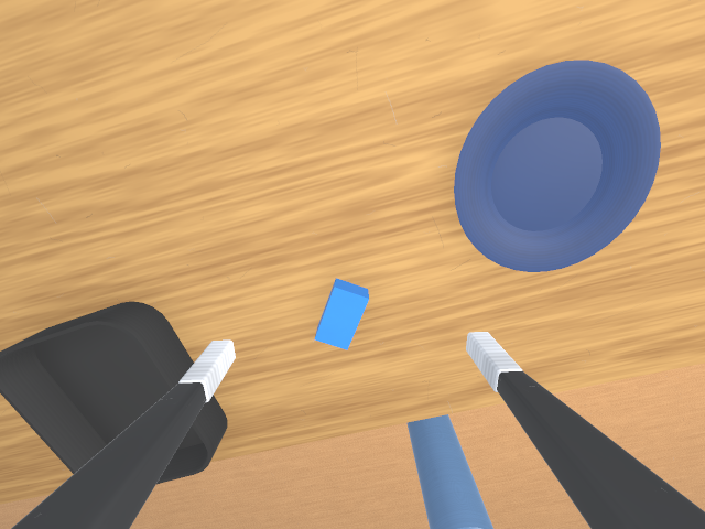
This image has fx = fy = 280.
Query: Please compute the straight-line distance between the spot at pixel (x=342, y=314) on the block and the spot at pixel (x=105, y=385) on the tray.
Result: about 296 mm
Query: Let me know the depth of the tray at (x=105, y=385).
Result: about 321 mm
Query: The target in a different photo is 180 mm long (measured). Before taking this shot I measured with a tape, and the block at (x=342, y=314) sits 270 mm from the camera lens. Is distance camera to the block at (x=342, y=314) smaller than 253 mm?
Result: no
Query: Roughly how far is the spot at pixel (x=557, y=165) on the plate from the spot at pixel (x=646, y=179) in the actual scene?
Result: about 73 mm
